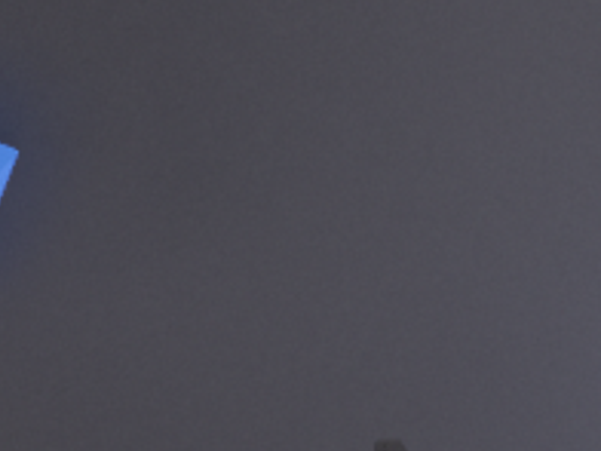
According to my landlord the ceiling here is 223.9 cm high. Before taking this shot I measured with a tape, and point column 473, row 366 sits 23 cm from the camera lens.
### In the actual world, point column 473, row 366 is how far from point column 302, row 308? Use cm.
3.6 cm

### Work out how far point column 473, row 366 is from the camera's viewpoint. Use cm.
23 cm

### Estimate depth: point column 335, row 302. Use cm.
22.5 cm

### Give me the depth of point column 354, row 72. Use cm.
21.2 cm

